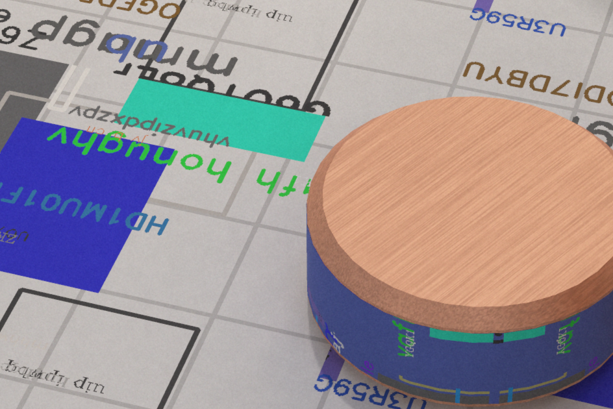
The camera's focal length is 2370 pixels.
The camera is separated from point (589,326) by 575 mm.
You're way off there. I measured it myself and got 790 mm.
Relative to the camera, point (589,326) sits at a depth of 790 mm.
